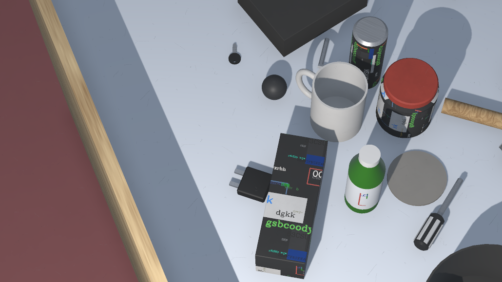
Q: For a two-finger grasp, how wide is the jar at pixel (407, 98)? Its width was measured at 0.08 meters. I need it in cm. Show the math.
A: Actual size ≈ 8.0 cm, as given
So the width is 8.0 cm.
